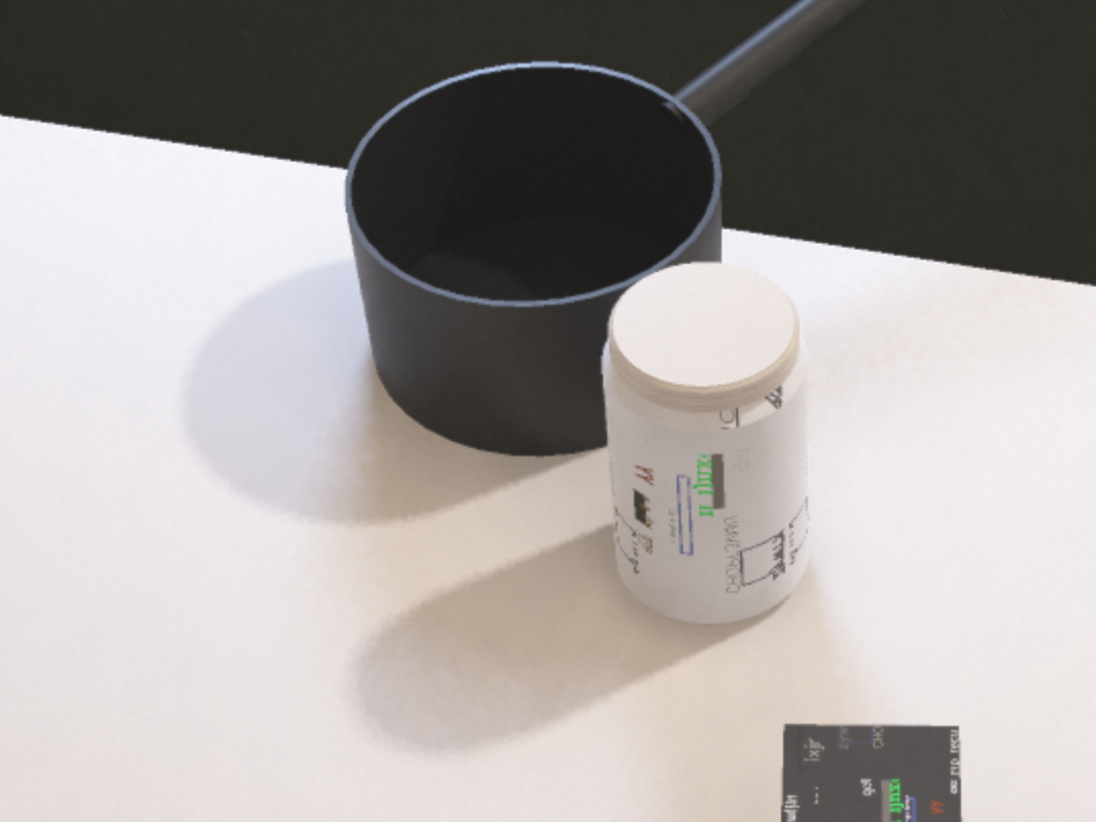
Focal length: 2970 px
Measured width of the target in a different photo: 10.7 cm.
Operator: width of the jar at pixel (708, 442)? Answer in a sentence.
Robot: Width-wise, the jar at pixel (708, 442) comes in at 8.1 cm.
